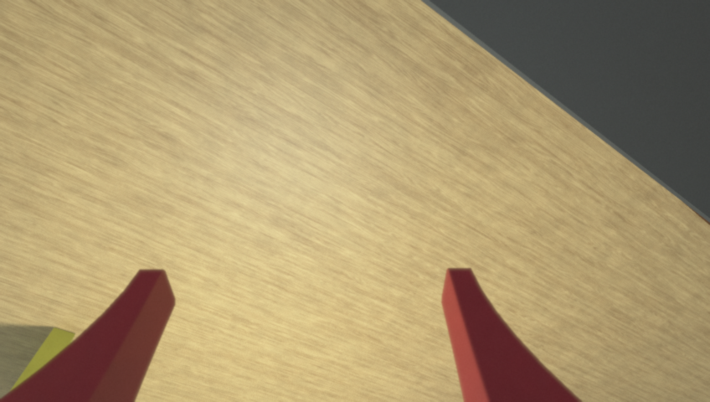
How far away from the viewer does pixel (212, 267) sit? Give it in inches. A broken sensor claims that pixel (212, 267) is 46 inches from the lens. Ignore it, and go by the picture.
Depth: 54.8 inches.
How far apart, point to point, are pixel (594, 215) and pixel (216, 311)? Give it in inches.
Close to 52.8 inches.
